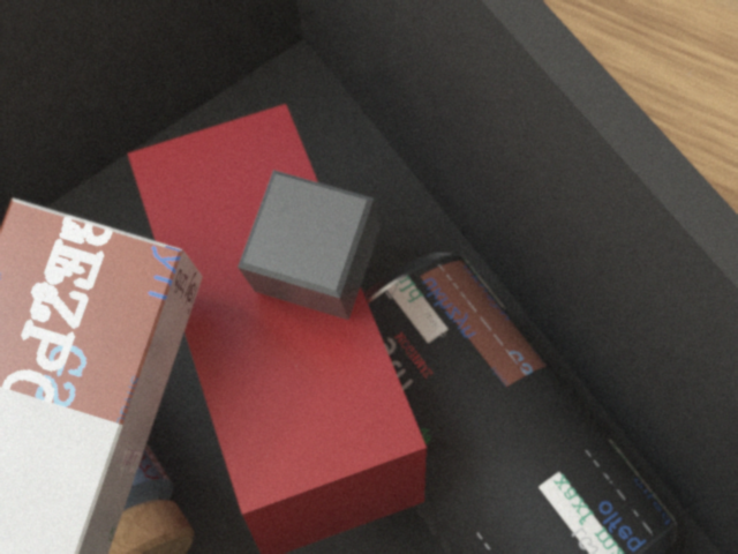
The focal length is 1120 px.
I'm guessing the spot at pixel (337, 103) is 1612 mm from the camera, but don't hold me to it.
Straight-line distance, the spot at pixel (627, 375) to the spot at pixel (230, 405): 137 mm.
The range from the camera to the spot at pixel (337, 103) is 464 mm.
